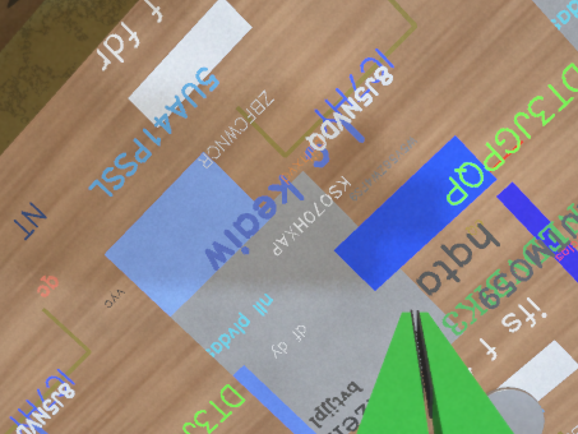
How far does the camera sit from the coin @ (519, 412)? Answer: 0.208 m from the camera.
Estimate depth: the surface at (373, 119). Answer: It's about 0.197 m away.
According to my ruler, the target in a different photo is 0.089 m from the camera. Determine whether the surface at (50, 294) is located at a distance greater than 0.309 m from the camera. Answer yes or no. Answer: no
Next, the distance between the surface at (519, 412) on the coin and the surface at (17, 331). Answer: Roughly 0.178 m.
